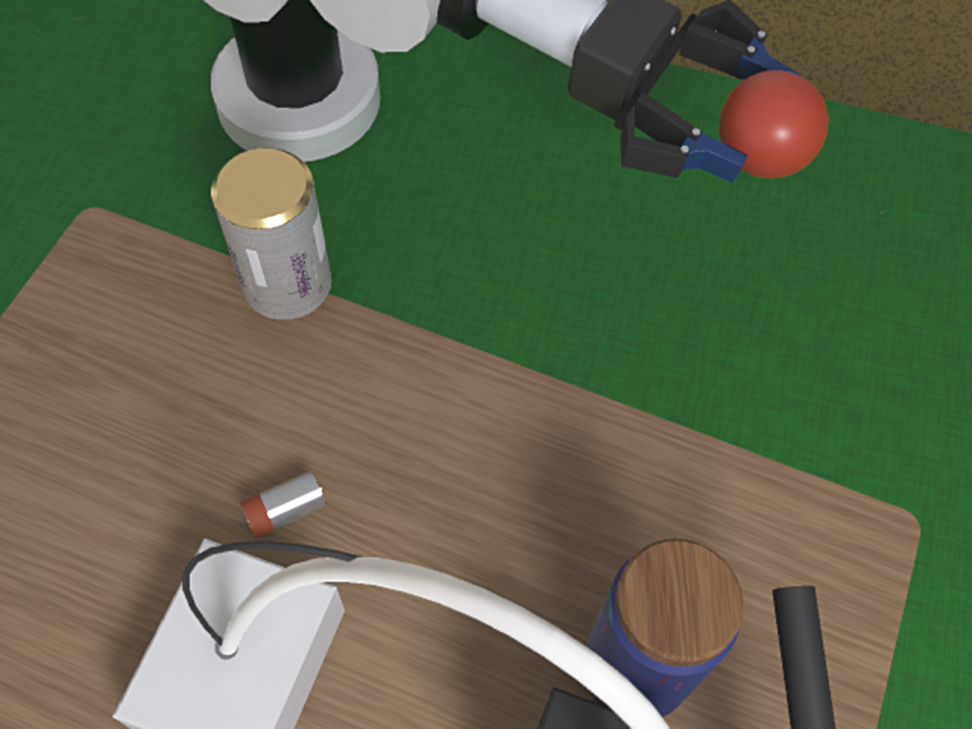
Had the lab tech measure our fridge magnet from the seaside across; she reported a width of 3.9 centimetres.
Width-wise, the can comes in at 6.2 centimetres.
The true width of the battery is 2.5 centimetres.
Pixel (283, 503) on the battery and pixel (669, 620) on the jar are 27.6 centimetres apart.
